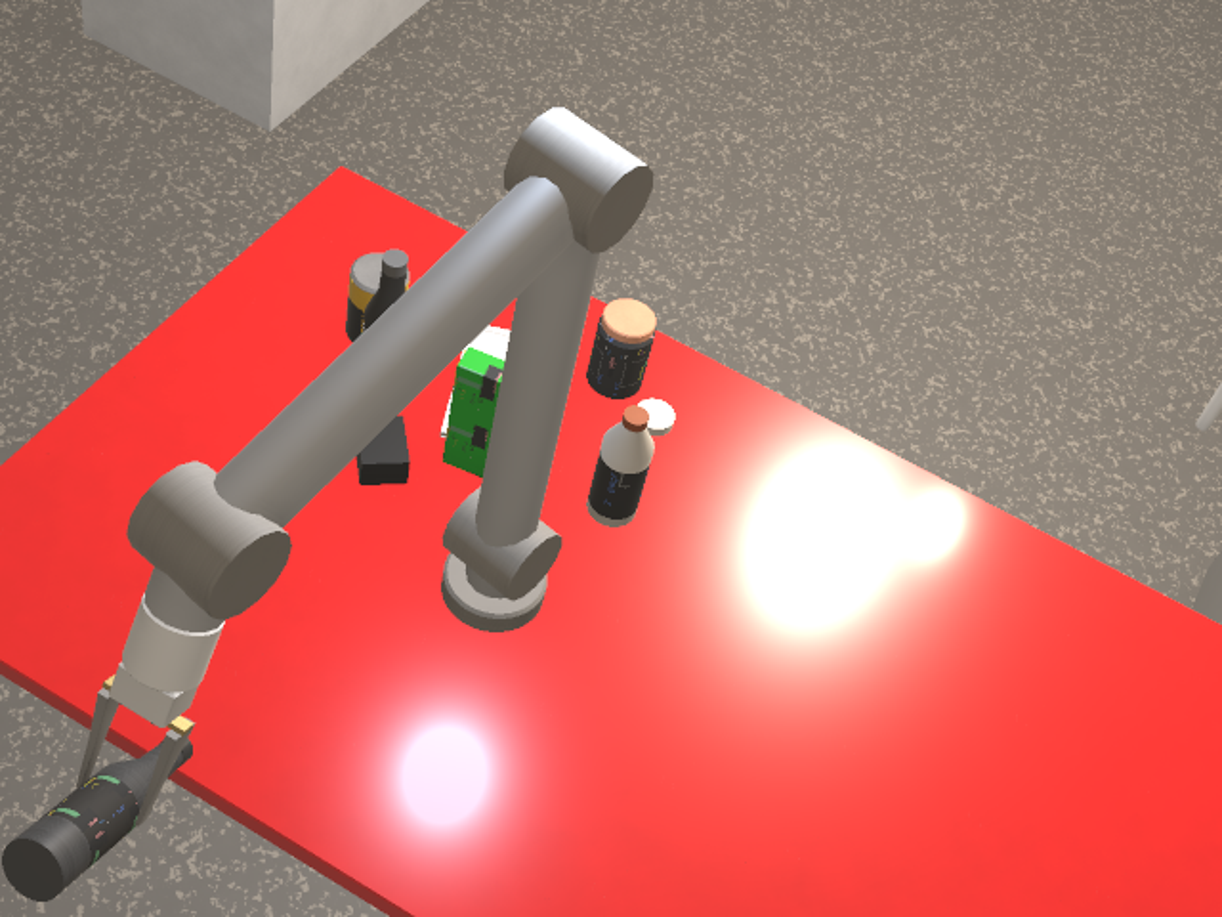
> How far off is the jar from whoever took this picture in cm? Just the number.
219
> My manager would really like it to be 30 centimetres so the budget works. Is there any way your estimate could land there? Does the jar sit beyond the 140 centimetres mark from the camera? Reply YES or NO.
YES
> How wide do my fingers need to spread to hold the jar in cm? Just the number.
7
